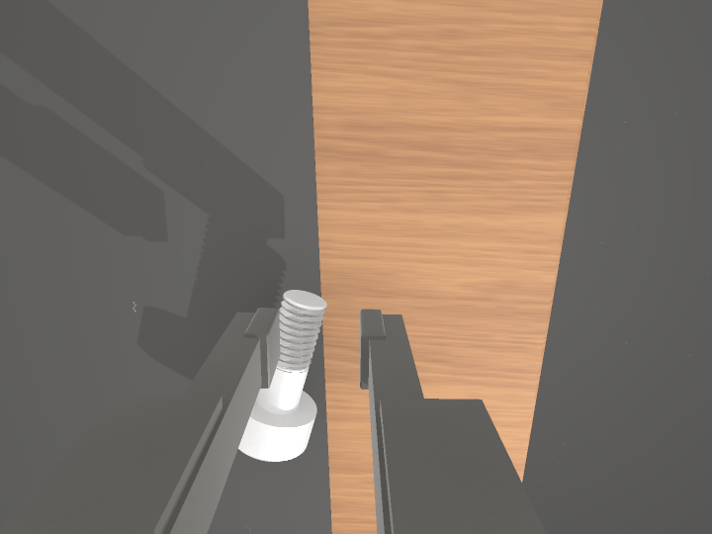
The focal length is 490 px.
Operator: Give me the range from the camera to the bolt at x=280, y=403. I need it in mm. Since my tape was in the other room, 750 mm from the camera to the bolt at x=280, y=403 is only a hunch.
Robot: 172 mm
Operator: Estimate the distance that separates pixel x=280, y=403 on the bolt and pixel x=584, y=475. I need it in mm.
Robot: 1318 mm
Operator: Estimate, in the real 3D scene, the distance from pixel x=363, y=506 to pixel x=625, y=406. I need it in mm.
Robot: 1199 mm
